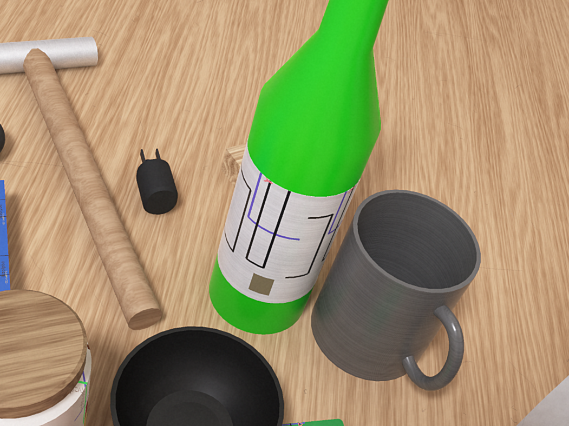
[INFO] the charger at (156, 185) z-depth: 23.3 in.
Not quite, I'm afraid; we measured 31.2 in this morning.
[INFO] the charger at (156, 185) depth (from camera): 31.2 in.
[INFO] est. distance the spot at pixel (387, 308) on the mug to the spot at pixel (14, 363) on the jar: 12.4 in.
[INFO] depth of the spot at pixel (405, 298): 25.4 in.
